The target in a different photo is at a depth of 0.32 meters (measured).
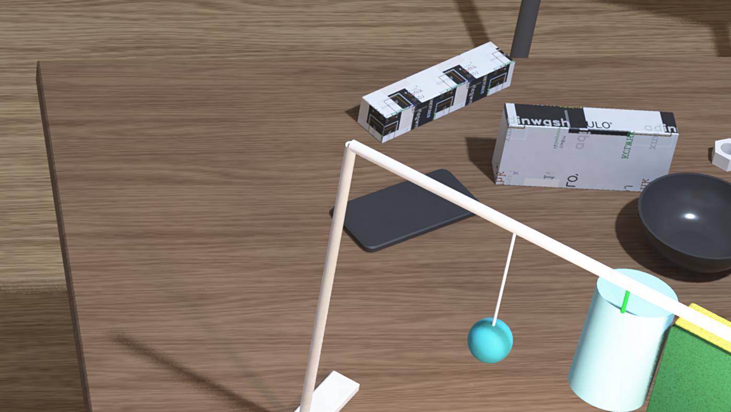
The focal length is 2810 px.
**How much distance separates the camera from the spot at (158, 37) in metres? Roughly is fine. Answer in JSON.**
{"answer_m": 4.3}

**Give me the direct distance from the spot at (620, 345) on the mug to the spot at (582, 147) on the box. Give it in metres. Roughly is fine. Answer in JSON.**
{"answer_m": 0.6}

